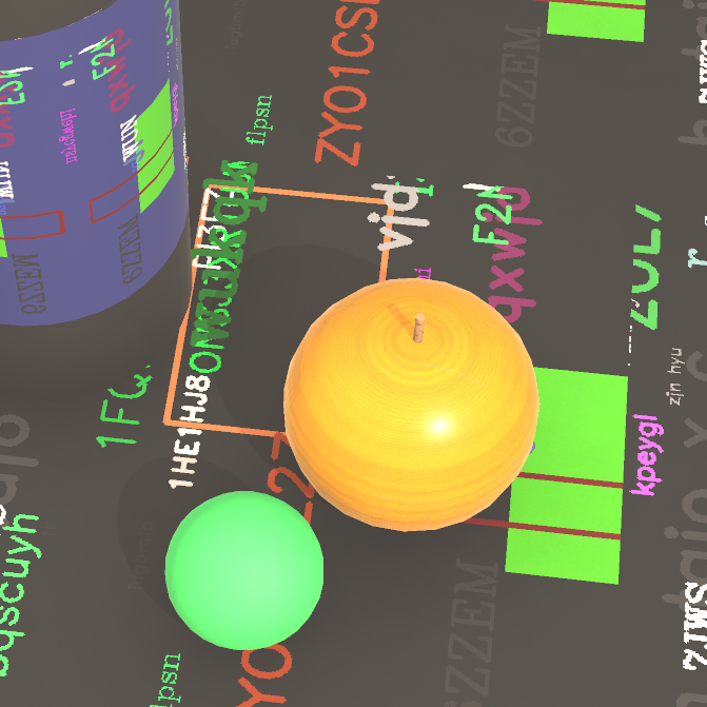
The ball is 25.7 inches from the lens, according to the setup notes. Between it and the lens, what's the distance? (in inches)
25.7 inches, going by the figure you gave.
